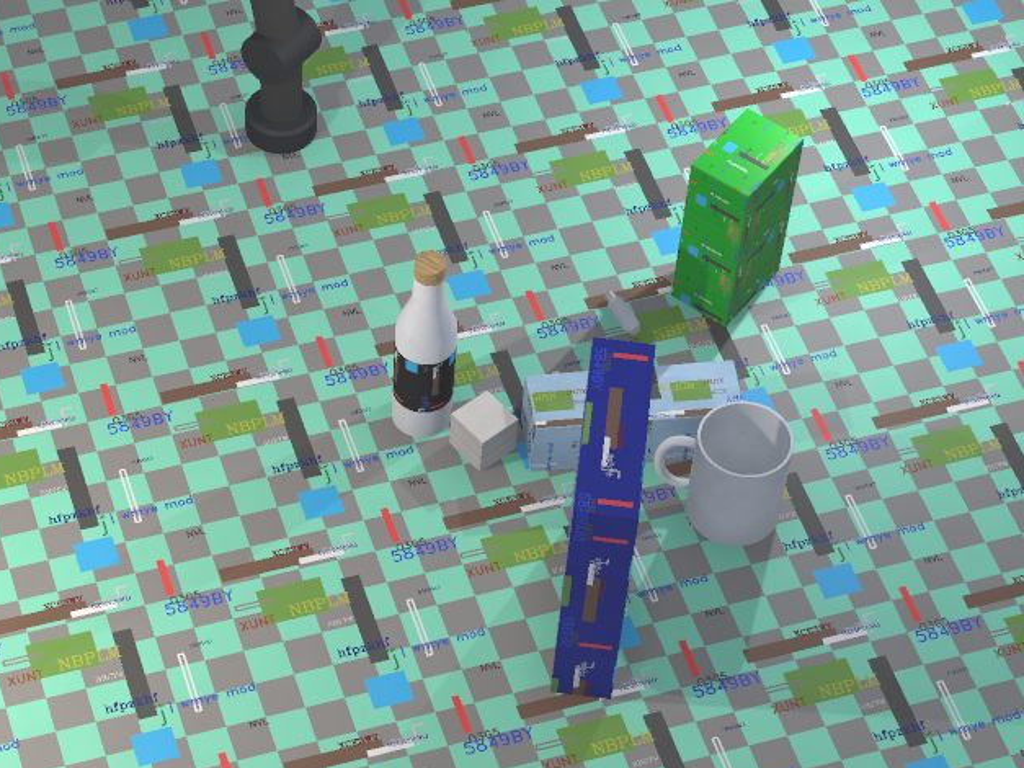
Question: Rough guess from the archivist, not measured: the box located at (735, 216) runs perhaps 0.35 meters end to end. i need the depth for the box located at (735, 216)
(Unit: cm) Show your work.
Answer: Real size ≈ 22.1 cm
Endpoints: (715, 319), (755, 113)
Apparent size = √((755 − 715)² + (319 − 113)²) = 210 px
Focal length ≈ 3140 px
Distance from the camera = focal length × real size / apparent size = 3140 × 22.1 / 210 = 330.4 cm
